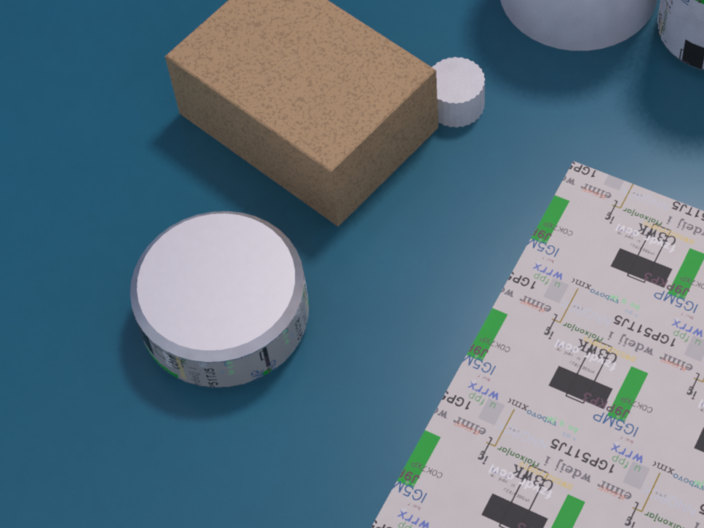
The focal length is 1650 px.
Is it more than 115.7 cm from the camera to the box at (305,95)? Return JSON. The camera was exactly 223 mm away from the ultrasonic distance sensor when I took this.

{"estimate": false}

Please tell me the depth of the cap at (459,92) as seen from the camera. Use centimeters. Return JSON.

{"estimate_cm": 86.4}

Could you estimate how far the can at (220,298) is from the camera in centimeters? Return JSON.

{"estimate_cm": 79.2}

